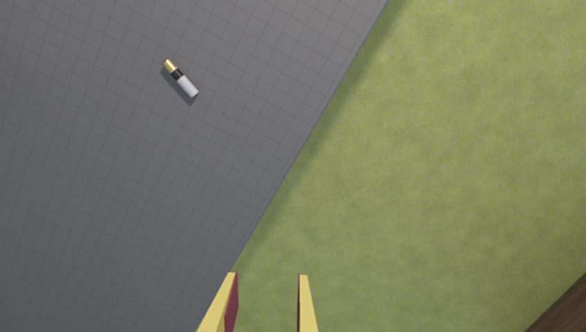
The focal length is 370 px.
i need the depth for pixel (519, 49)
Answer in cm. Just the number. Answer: 104.1
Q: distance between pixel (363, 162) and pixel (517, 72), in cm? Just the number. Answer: 50.1
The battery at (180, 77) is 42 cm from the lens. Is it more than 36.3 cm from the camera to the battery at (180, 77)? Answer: yes
